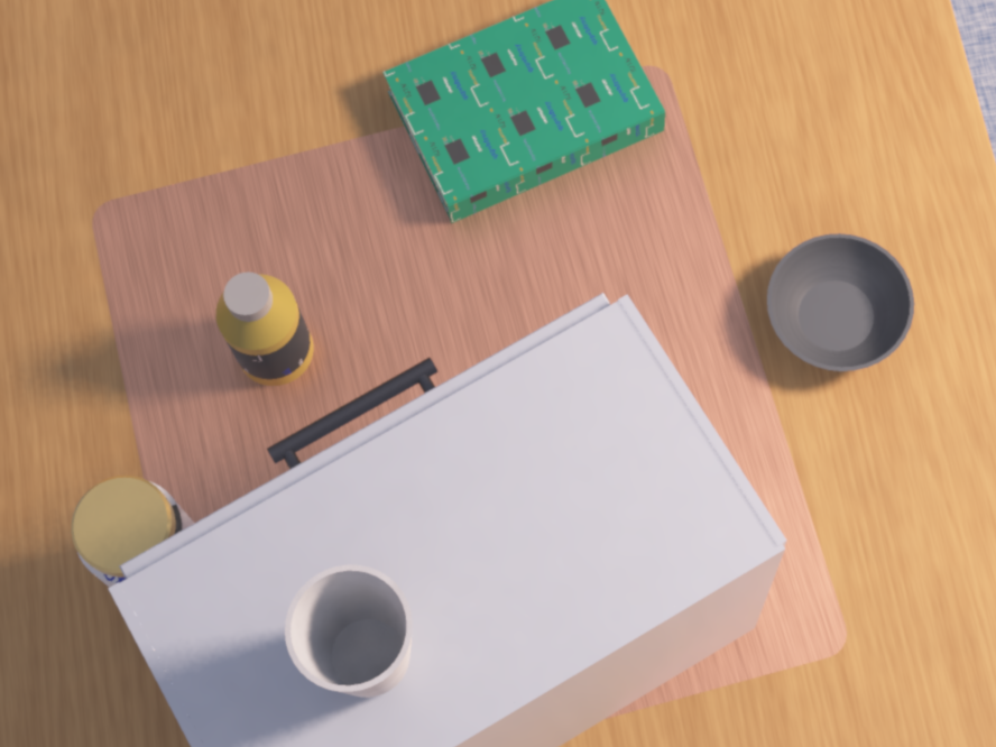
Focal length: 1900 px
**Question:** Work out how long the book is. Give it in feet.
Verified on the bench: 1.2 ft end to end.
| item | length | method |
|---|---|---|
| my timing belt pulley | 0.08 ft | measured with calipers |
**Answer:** 1.2 ft

